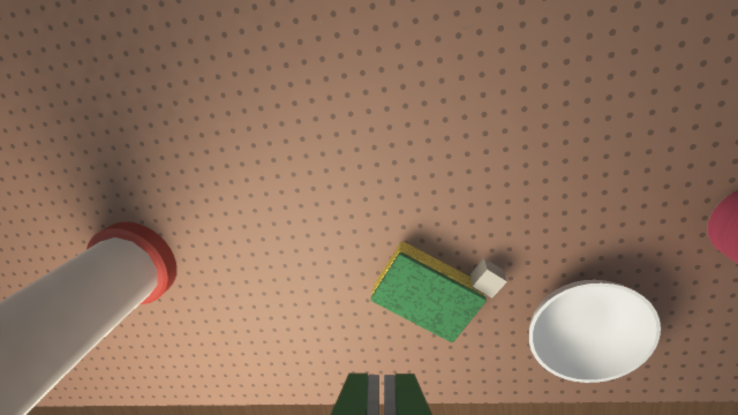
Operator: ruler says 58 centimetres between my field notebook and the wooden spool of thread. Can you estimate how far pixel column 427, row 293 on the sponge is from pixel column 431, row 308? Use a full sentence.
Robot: Pixel column 427, row 293 on the sponge and pixel column 431, row 308 are 1.7 centimetres apart.
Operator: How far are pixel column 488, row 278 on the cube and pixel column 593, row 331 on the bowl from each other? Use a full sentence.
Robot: Between pixel column 488, row 278 on the cube and pixel column 593, row 331 on the bowl, the distance is 12.4 centimetres.
